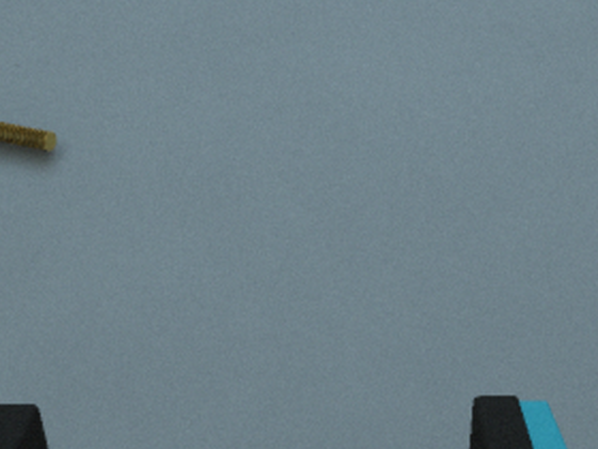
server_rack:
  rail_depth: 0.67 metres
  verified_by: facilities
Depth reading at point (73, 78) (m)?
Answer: ~0.267 metres
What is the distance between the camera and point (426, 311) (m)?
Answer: ~0.213 metres
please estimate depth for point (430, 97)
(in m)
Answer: ~0.244 metres
